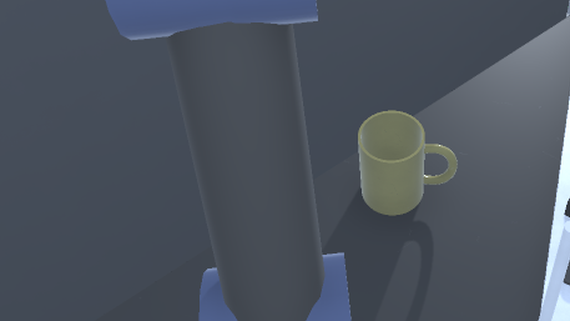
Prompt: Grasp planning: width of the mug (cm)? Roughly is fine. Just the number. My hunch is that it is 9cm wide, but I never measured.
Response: 10

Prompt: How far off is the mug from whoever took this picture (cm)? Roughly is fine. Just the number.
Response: 83

